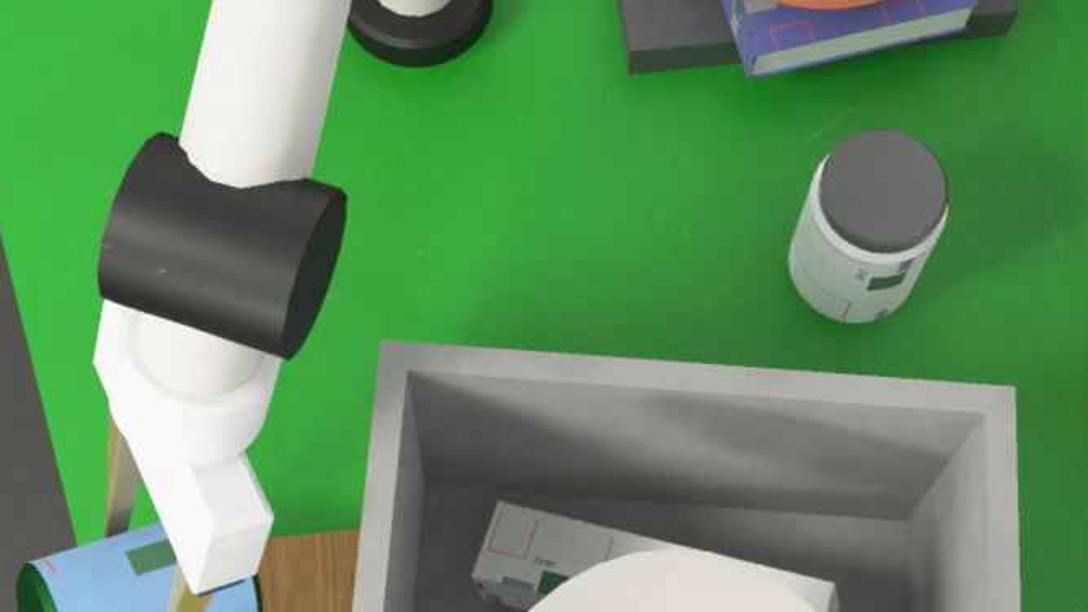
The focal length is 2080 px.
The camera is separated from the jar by 1113 mm.
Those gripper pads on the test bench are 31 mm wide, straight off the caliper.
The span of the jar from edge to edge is 72 mm.
